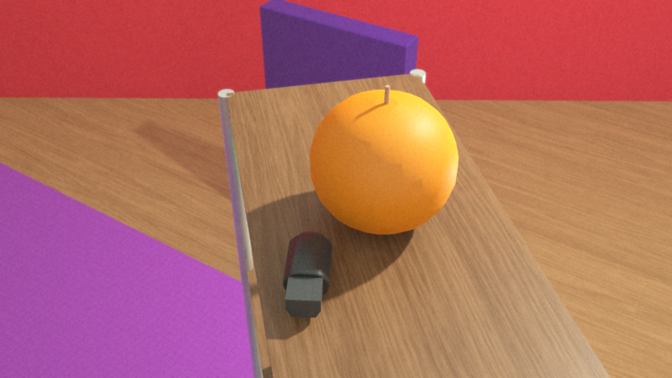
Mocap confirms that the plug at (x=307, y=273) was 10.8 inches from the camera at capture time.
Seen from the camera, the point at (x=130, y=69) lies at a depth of 107 inches.
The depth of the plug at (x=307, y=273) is 10.8 inches.
